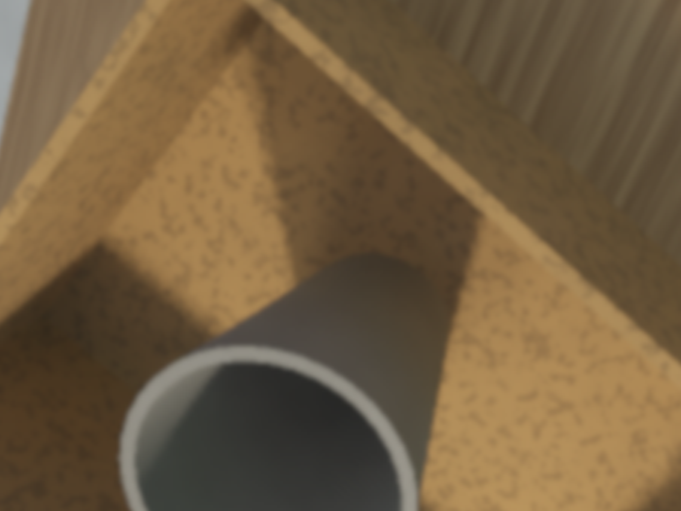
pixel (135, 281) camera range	29.4 centimetres
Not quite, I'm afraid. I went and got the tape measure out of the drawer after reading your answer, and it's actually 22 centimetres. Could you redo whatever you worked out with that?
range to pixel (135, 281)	22 centimetres
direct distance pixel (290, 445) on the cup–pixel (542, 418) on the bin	5.7 centimetres
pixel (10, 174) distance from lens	22.3 centimetres
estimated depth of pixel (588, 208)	16.6 centimetres
